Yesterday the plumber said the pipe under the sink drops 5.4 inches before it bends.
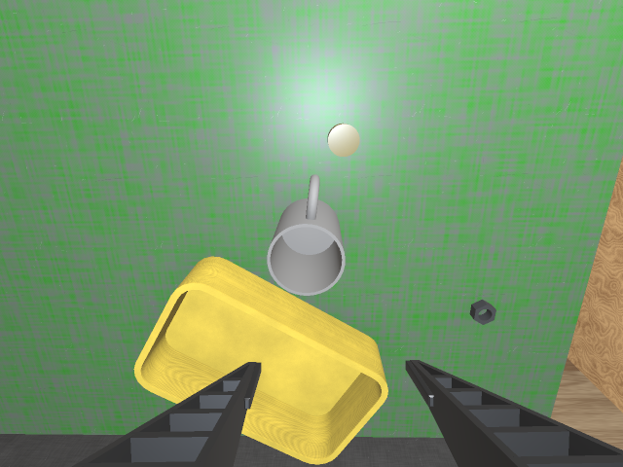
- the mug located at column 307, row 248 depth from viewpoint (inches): 16.6
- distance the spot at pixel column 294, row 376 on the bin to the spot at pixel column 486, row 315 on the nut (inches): 10.6
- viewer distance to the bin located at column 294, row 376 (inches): 19.2
